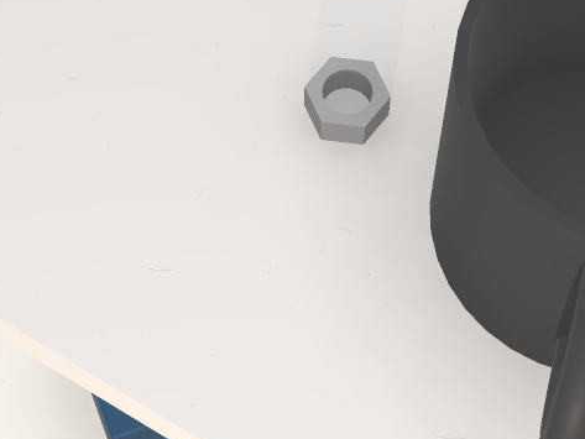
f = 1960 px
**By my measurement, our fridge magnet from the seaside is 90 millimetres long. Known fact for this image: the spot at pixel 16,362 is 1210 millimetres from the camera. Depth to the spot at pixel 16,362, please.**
1210 millimetres, going by the figure you gave.

